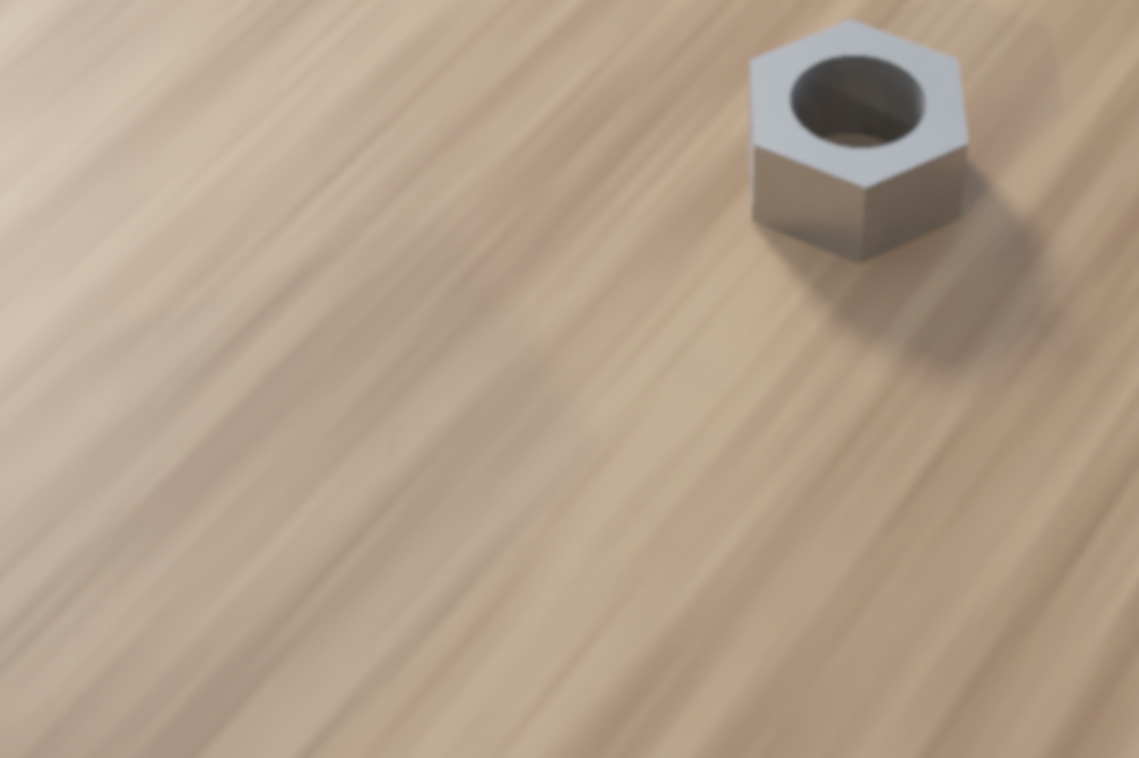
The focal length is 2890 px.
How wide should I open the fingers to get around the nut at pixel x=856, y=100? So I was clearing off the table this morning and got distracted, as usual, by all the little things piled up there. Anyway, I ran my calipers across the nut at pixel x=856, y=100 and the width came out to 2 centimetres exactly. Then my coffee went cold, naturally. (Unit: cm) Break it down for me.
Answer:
Physical size = 2.0 cm (your figure)
So the width is 2.0 cm.
